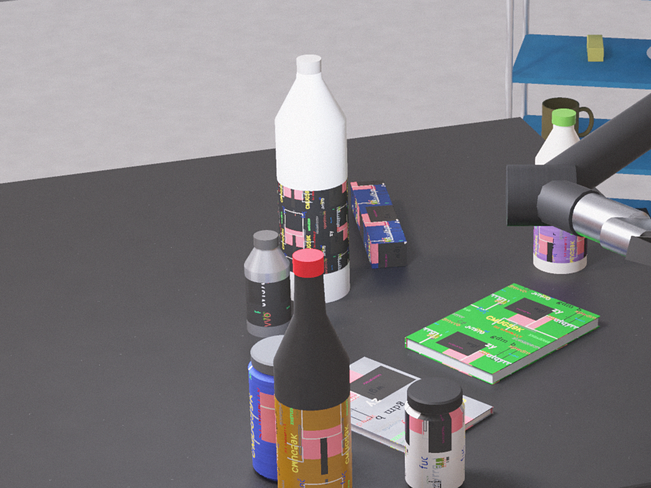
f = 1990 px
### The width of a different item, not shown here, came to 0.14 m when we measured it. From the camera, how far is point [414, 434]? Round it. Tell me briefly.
The depth at point [414, 434] is 2.1 m.

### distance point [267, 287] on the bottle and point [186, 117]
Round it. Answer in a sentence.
Taking depth into account, point [267, 287] on the bottle and point [186, 117] are 3.2 m apart.

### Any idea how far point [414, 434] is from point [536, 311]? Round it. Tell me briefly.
The 3D distance between point [414, 434] and point [536, 311] comes to 0.4 m.

